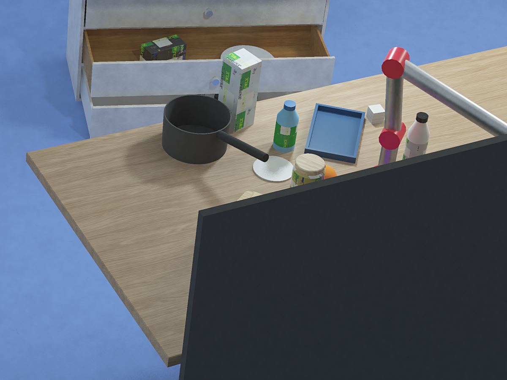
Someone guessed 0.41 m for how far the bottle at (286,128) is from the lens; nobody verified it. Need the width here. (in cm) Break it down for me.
Depth ≈ 436.3 cm
Edges: (275, 124), (297, 127)
Size in the image = √((297 − 275)² + (127 − 124)²) = 22 px
Focal length ≈ 1740 px
True size = depth × size in the image / focal length = 436.3 × 22 / 1740 = 5.5 cm
